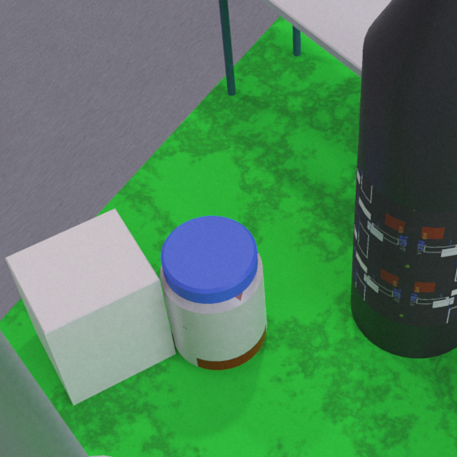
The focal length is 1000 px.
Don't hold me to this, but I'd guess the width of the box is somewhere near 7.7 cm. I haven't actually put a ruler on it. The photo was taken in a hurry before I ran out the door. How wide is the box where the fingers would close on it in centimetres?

7.8 cm

